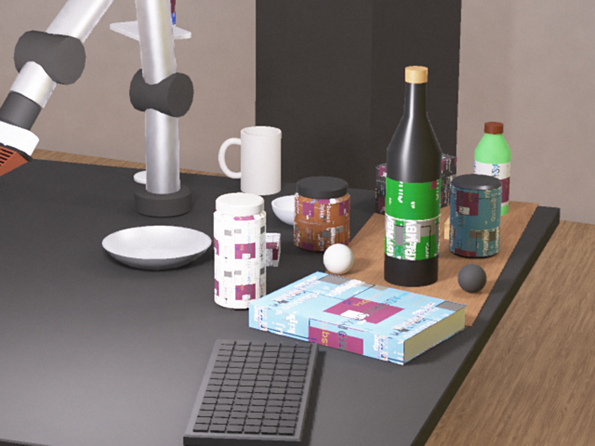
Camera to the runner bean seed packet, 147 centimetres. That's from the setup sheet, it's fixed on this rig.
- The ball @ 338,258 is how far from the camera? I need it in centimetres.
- 256 centimetres
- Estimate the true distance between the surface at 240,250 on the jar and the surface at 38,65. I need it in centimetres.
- 40 centimetres
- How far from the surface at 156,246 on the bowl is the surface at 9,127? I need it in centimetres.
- 30 centimetres
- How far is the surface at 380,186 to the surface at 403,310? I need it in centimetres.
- 53 centimetres
